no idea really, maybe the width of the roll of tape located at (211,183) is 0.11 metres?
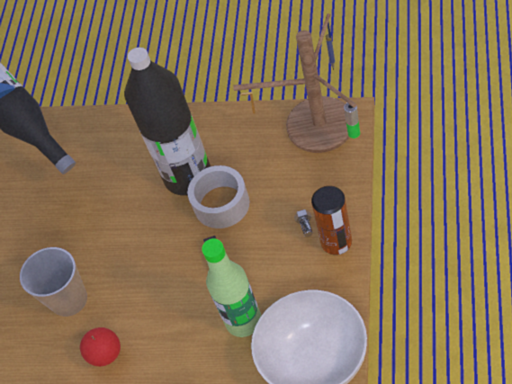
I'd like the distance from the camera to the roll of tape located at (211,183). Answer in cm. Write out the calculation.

Physical size ≈ 9.3 cm
Edge pixels: (192, 205), (245, 188)
Apparent size = sqrt((245 - 192)^2 + (205 - 188)^2) = 56 px
Focal length ≈ 940 px
Distance = focal length * physical size / apparent size = 940 * 9.3 / 56 = 156.1 cm
